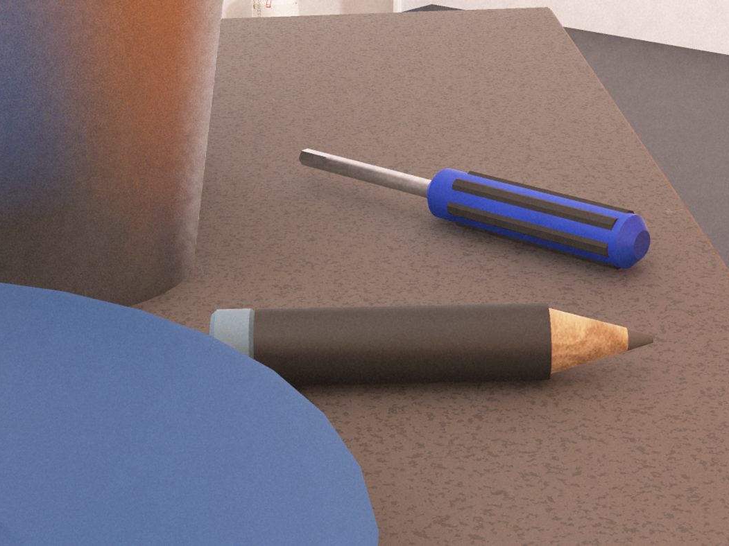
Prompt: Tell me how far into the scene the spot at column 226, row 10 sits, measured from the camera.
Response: about 230.9 centimetres

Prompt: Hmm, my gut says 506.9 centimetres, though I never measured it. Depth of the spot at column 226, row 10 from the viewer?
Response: about 230.9 centimetres

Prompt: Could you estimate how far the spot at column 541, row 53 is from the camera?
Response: about 58.7 centimetres

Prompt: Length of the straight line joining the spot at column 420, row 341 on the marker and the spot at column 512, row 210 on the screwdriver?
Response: about 8.5 centimetres

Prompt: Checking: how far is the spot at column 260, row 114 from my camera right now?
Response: about 52.3 centimetres

